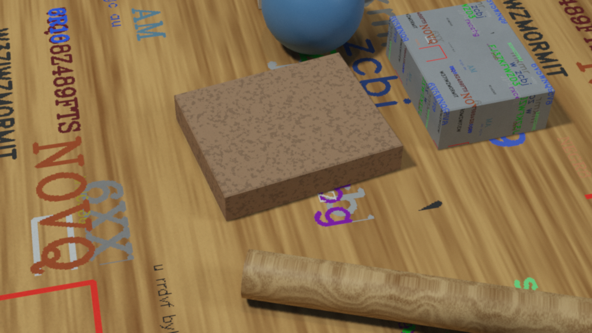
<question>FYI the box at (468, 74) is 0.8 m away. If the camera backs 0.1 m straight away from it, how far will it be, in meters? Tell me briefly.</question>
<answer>Going by the figure you gave, it's 0.9 m.</answer>
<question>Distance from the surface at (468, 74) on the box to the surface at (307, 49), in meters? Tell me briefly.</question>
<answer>0.136 m</answer>
